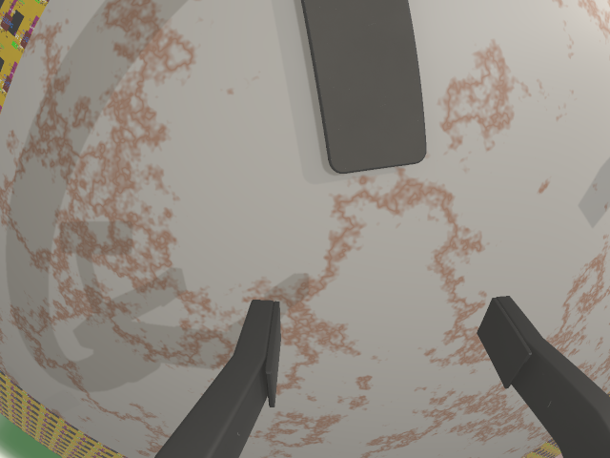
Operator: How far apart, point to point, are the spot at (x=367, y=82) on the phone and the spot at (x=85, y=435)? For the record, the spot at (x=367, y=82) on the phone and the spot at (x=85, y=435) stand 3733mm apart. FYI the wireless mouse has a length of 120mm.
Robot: 3733mm.
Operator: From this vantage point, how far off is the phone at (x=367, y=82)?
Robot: 242mm.
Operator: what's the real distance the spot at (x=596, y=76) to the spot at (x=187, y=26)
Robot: 462mm.
